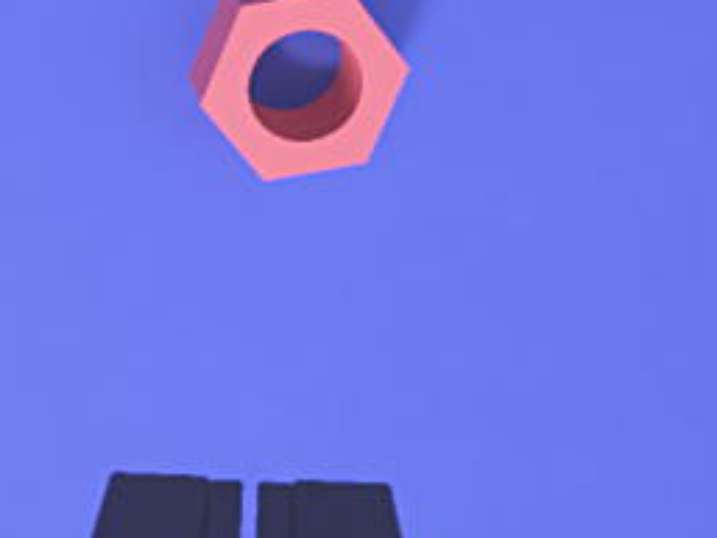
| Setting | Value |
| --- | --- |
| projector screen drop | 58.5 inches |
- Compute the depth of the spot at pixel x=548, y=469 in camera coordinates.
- 9.9 inches
